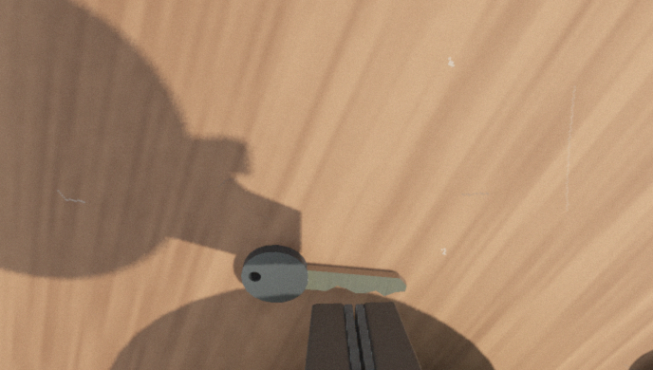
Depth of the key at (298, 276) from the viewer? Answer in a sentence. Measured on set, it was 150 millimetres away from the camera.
Measured from the camera, the key at (298, 276) is 150 millimetres away.

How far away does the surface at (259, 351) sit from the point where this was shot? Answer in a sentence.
Along the camera's viewing axis, the surface at (259, 351) is 175 millimetres out.

